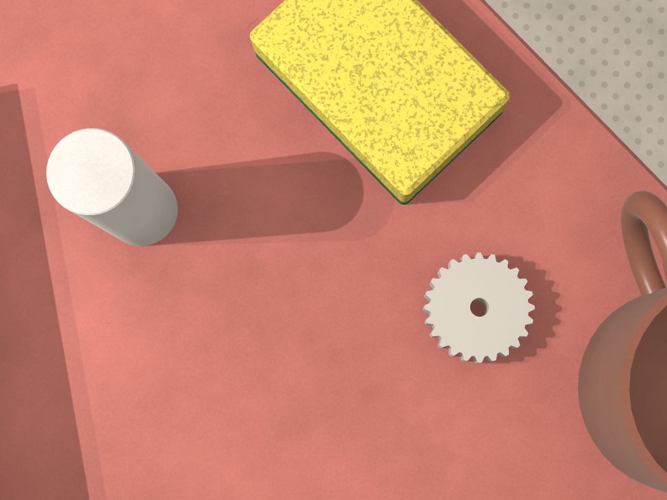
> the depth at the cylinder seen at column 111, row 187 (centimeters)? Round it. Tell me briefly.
38 centimetres.
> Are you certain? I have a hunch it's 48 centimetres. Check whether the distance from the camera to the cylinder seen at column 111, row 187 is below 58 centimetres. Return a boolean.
true
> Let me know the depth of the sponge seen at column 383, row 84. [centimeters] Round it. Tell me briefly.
The depth is 44 centimetres.
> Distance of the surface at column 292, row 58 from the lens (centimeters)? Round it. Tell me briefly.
I'd say 44 centimetres.
